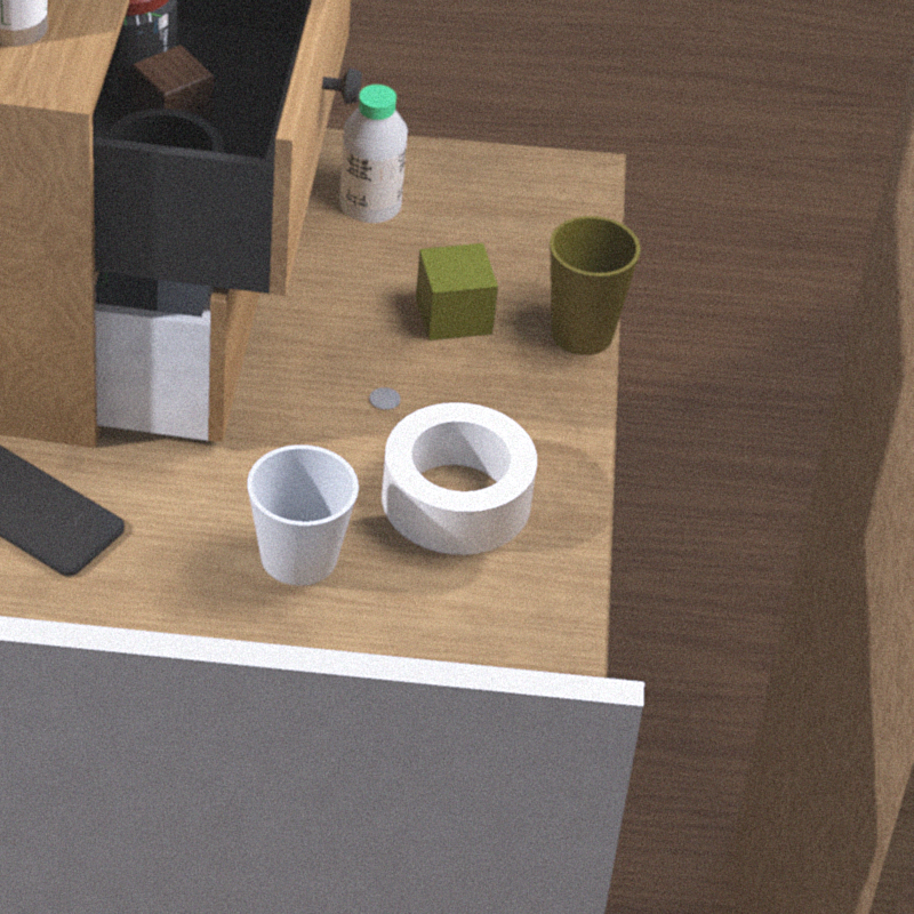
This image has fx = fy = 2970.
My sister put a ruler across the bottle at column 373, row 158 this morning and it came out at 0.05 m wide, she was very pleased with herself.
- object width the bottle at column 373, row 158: 0.05 m
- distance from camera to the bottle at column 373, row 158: 2.4 m
